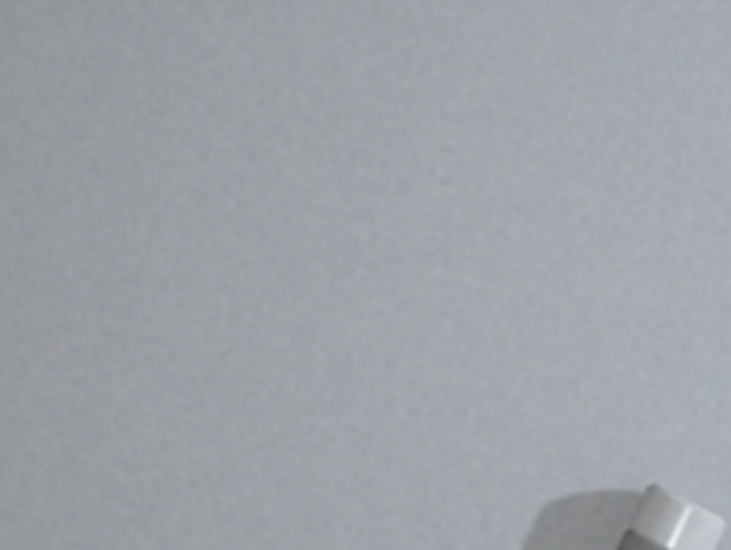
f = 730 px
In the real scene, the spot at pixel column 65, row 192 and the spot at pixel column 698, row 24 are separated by 16.7 cm, point to point.
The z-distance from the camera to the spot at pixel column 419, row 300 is 17.7 cm.
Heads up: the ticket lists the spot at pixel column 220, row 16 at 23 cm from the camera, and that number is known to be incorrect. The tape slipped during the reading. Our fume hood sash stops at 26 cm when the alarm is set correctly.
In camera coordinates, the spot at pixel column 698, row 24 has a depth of 17.5 cm.
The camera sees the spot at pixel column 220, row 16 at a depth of 21 cm.
